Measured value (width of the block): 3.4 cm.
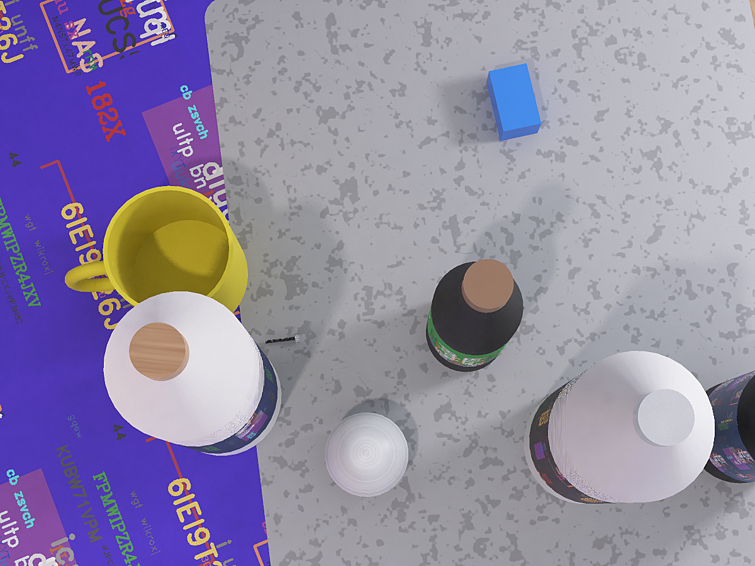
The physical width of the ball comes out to 6.2 cm.
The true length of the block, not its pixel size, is 5.6 cm.
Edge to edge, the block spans 3.4 cm.
